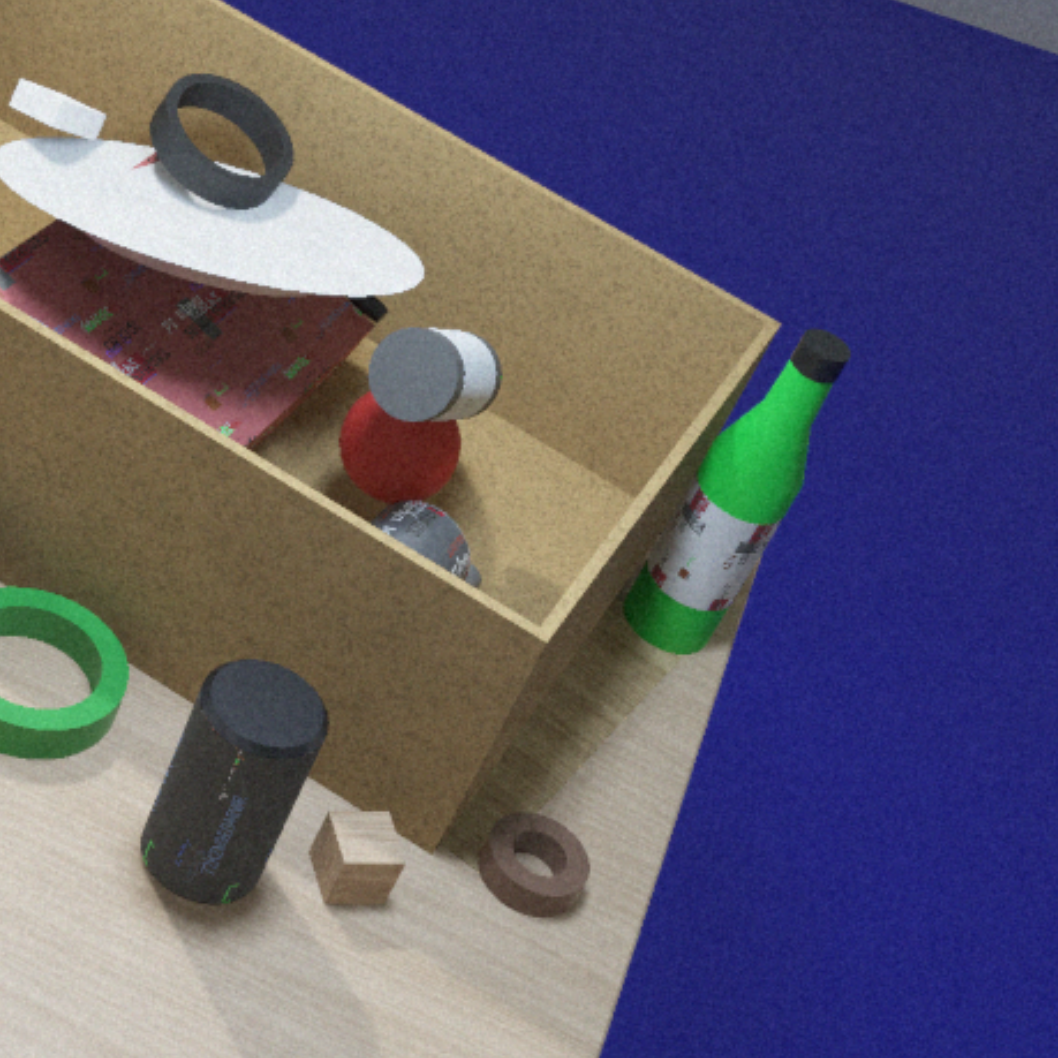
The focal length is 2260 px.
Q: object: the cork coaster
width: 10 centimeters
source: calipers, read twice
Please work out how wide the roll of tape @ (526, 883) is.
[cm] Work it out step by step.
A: Distance from the camera ≈ 123.3 cm
Edges: (487, 842), (582, 889)
Size in pixels = √((582 - 487)² + (889 - 842)²) = 106 px
Actual size = distance from the camera · size in pixels / focal length = 123.3 · 106 / 2260 = 5.8 cm
